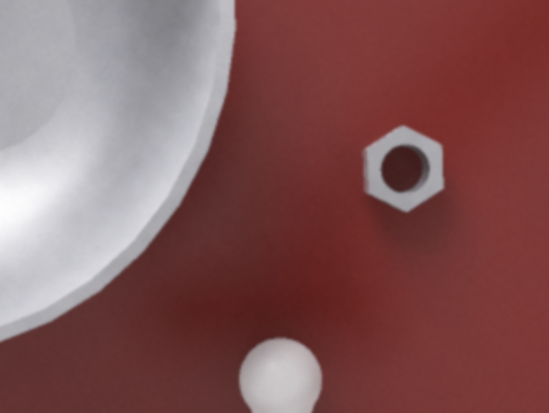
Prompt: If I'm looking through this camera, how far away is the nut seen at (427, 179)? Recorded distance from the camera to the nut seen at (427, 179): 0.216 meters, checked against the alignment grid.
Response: 0.216 meters.

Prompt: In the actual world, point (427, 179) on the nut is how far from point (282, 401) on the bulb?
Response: 0.068 meters

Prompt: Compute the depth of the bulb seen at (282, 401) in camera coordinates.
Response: It's 0.207 meters away.

